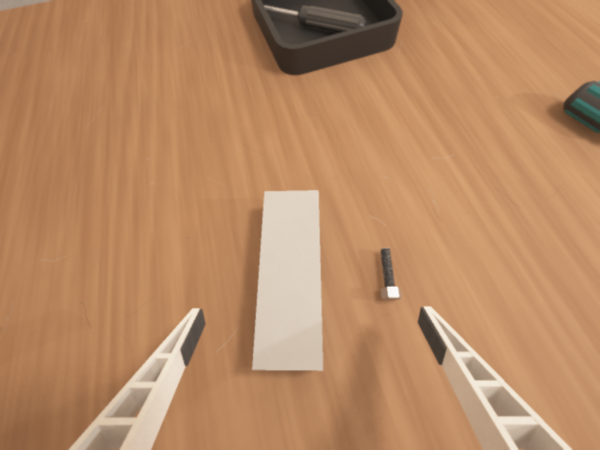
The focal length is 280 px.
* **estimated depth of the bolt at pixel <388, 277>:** 0.154 meters
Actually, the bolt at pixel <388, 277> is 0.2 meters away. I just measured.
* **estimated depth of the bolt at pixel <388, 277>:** 0.2 meters
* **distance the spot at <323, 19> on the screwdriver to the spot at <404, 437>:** 0.396 meters
